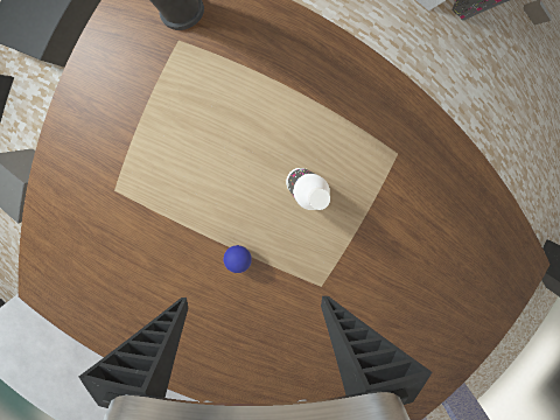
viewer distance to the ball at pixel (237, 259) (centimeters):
48.6
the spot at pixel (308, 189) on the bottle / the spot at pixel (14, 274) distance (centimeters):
245
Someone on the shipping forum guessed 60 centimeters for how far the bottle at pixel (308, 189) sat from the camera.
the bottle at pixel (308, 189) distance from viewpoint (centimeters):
38.3
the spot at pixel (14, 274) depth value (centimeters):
129.5
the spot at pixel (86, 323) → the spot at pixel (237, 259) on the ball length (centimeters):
53.3
